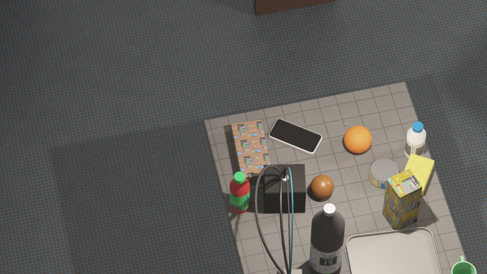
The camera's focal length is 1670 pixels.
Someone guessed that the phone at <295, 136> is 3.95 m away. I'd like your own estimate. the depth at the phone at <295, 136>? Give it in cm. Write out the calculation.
Real size ~ 14.3 cm
Edge pixels: (272, 127), (318, 145)
Size in pixels = sqrt((318 - 272)**2 + (145 - 127)**2) = 49 px
Depth = focal length * real size / size in pixels = 1670 * 14.3 / 49 = 487.4 cm
